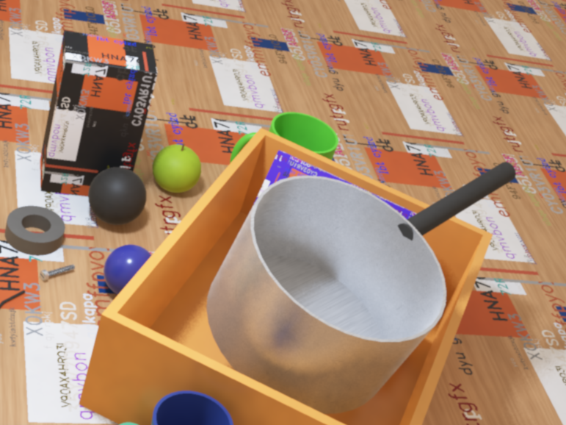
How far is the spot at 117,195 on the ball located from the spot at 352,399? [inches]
The direct distance between the spot at 117,195 on the ball and the spot at 352,399 works out to 15.2 inches.
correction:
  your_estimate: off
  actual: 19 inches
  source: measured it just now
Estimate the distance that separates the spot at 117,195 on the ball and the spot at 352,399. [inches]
From the spot at 117,195 on the ball to the spot at 352,399 it is 19 inches.
